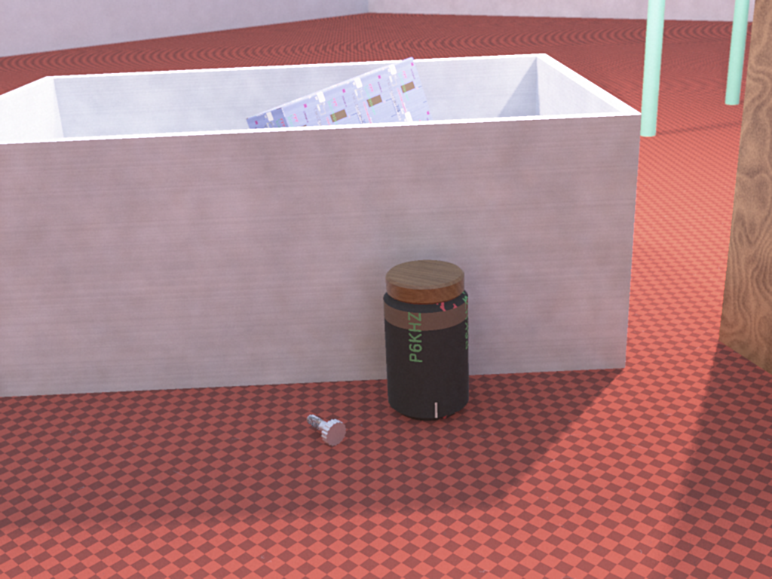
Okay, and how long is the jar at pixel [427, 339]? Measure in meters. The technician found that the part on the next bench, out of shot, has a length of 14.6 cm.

0.125m

